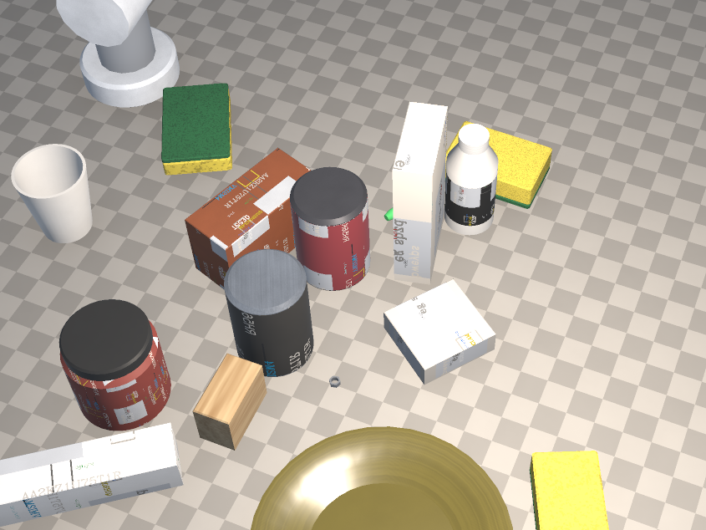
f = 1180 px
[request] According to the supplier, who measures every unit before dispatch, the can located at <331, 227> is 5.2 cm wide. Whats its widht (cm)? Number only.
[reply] 5.2
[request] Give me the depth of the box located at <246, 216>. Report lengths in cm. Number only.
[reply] 82.6
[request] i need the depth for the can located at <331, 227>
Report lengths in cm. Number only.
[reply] 79.7
